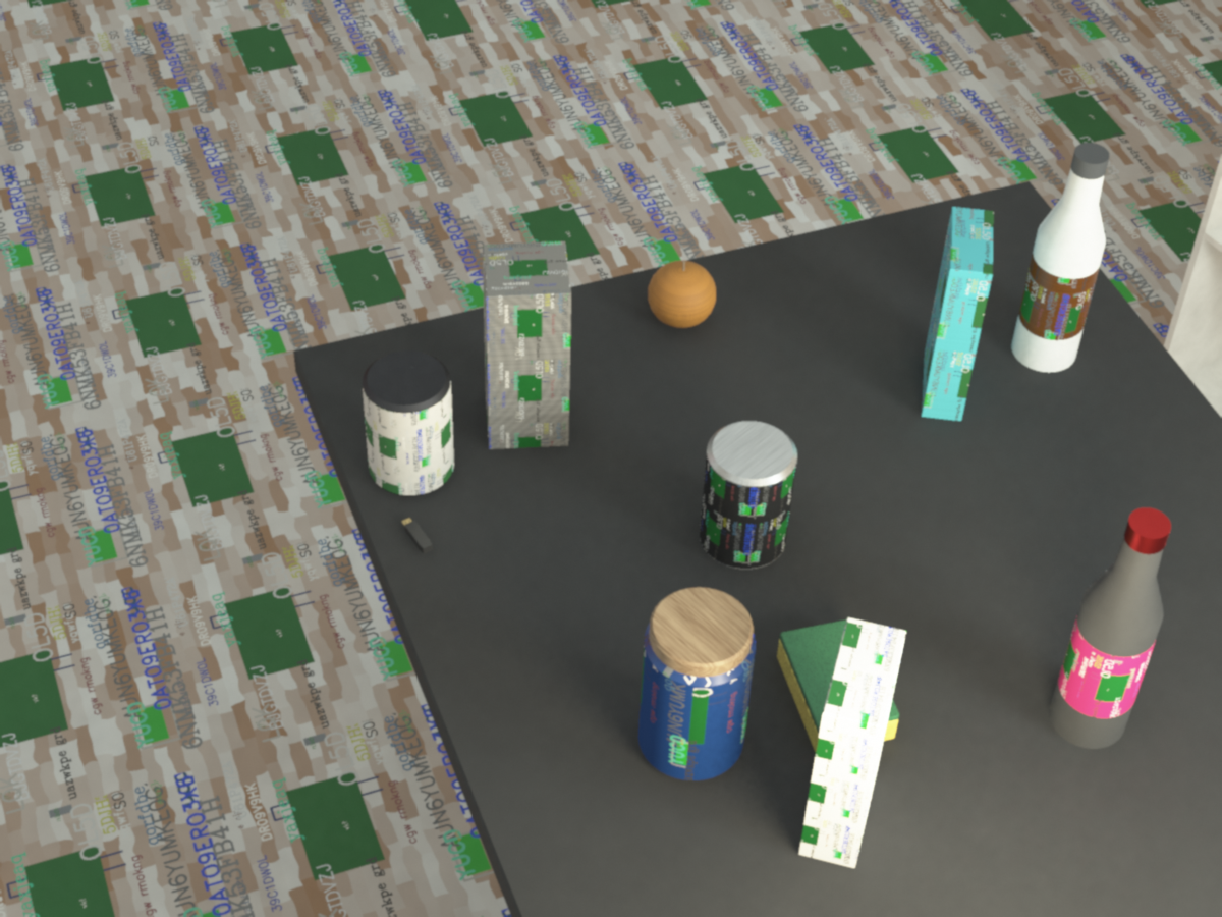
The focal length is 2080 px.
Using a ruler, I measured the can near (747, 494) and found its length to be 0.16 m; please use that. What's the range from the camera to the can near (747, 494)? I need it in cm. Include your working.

Actual size ≈ 16.0 cm (from the question)
Edges: (739, 567), (755, 422)
Size in the image = √((755 − 739)² + (567 − 422)²) = 146 px
Depth = focal length × actual size / size in the image = 2080 × 16.0 / 146 = 227.9 cm
